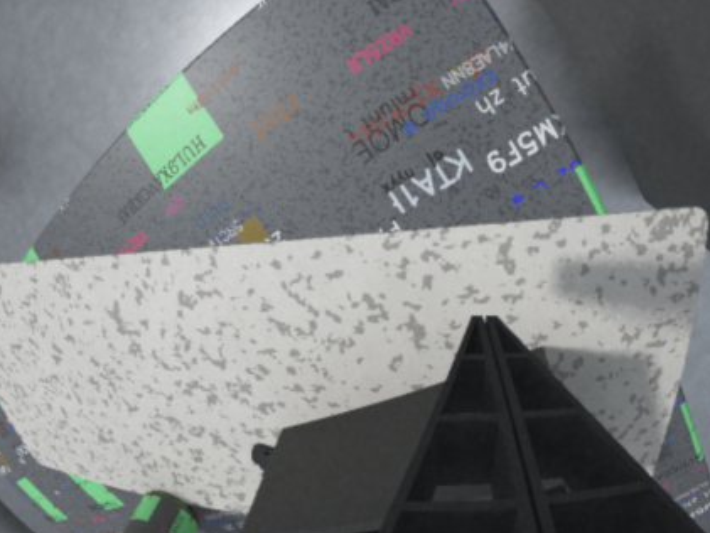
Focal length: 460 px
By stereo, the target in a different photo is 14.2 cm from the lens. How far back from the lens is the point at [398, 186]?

The point at [398, 186] sits about 19.2 cm away.

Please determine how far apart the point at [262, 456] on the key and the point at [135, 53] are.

approx 124.9 cm

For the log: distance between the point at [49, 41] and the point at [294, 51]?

Roughly 152 cm in a straight line.

